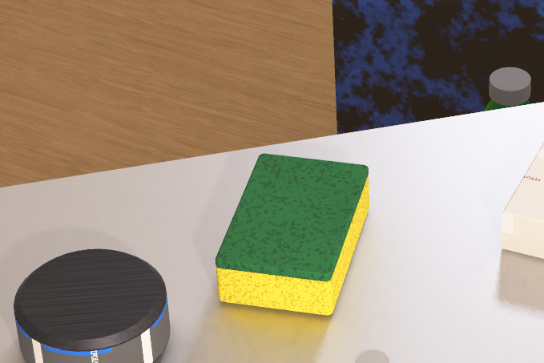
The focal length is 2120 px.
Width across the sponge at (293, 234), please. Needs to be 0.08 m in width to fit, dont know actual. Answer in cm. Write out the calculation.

Depth ≈ 123.0 cm
Endpoints: (230, 225), (356, 241)
Size in pixels = √((356 - 230)² + (241 - 225)²) = 127 px
Actual size = depth × size in pixels / focal length = 123.0 × 127 / 2120 = 7.4 cm
